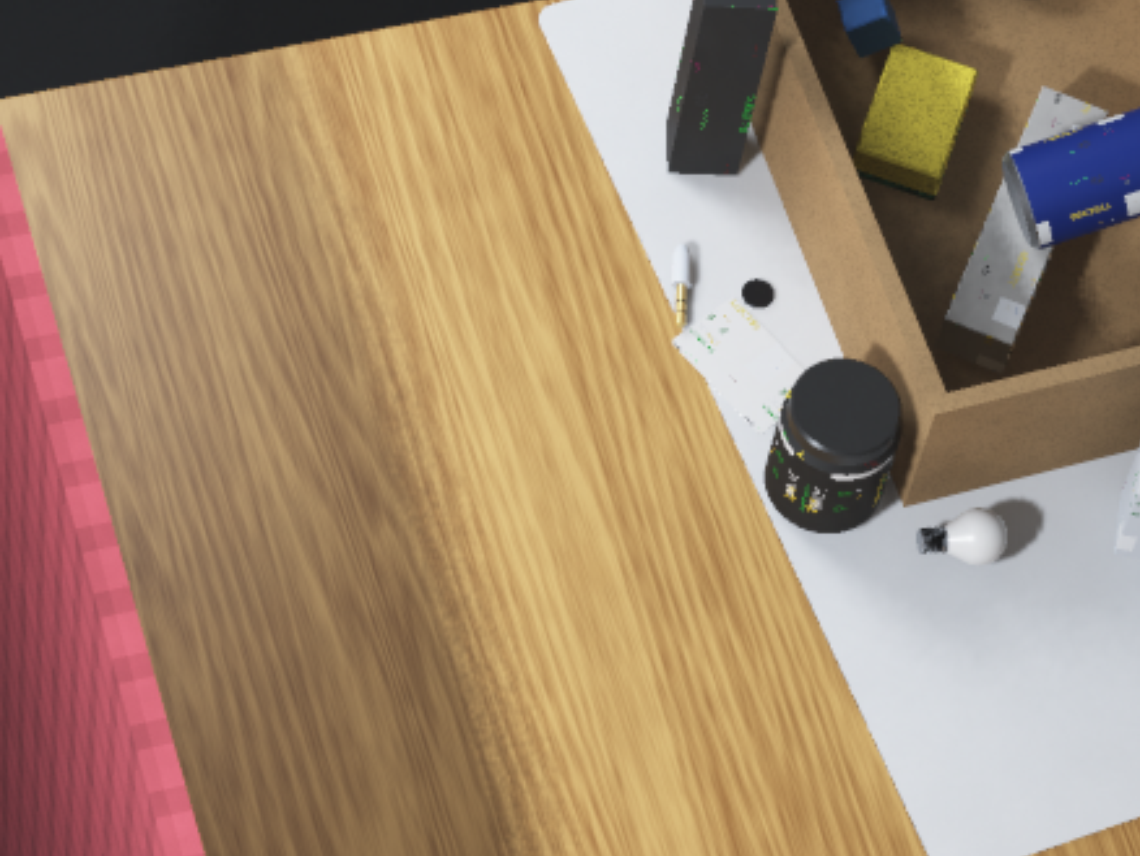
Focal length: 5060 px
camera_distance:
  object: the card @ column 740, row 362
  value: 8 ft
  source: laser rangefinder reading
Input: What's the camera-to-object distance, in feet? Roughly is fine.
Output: 8 ft
